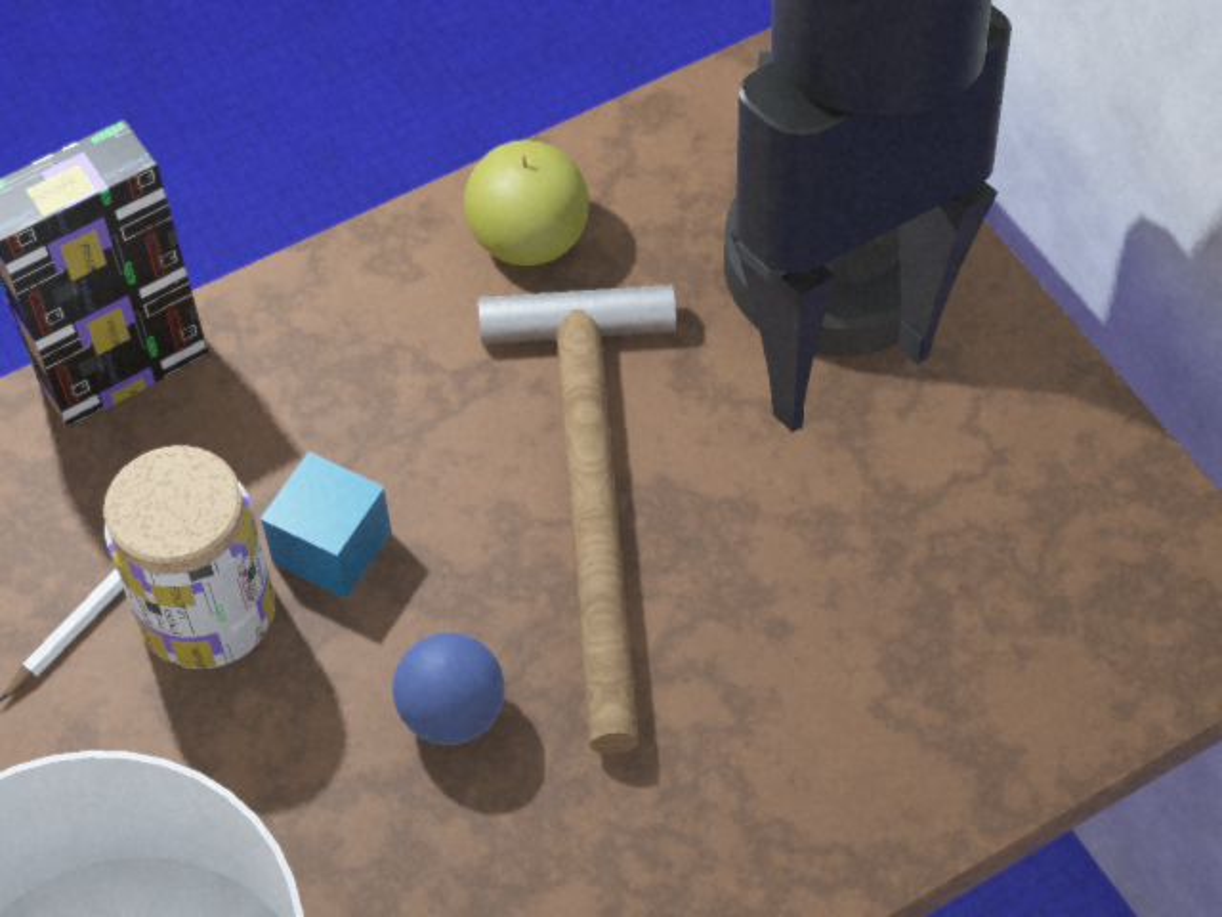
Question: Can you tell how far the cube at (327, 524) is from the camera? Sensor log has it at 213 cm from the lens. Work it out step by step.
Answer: Depth ≈ 213.0 cm (your figure)
No estimate is needed, so the answer is 213.0 cm.
